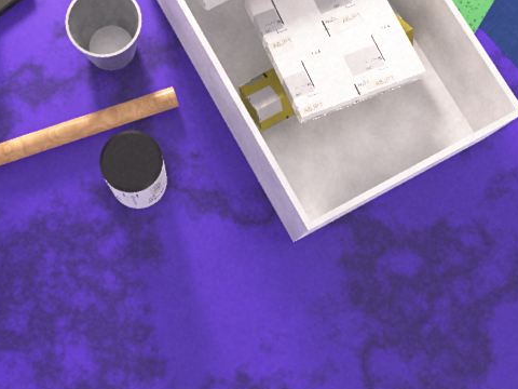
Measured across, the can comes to 2.5 inches.
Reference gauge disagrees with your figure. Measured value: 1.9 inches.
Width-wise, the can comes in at 1.9 inches.
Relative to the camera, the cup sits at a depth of 28.2 inches.
